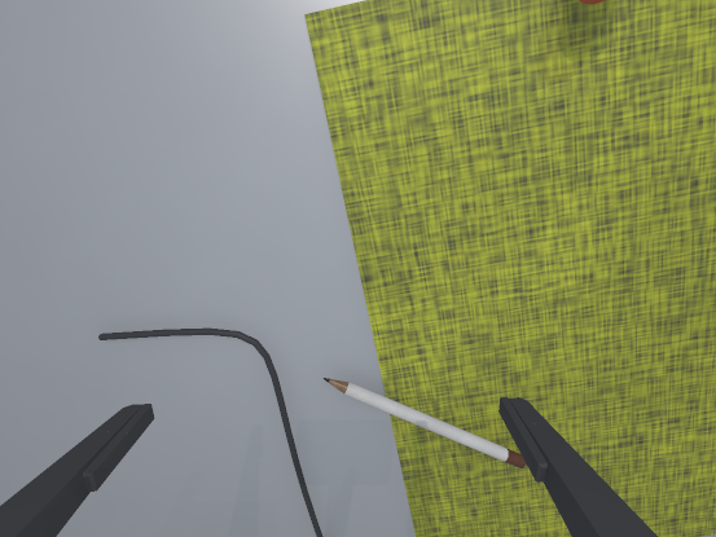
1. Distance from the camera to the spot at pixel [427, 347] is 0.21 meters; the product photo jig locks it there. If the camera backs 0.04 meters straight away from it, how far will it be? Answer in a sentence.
Going by the figure you gave, it's 0.25 meters.
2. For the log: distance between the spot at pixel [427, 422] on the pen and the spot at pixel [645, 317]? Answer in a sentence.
The vector from the spot at pixel [427, 422] on the pen to the spot at pixel [645, 317] has a length of 0.14 meters.
